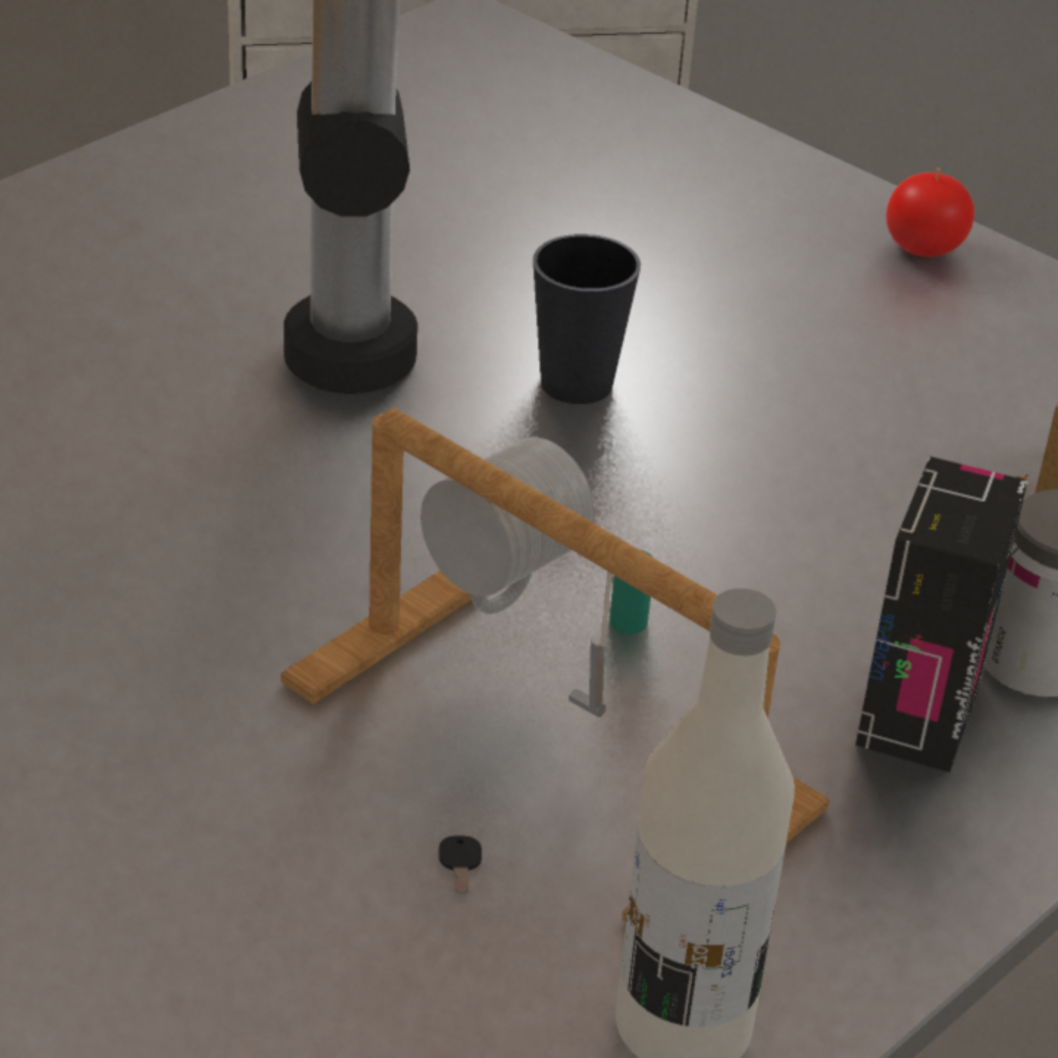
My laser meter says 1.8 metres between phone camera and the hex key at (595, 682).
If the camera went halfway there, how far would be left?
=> 0.9 metres
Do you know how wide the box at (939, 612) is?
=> 0.083 metres
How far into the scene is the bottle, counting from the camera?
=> 1.496 metres
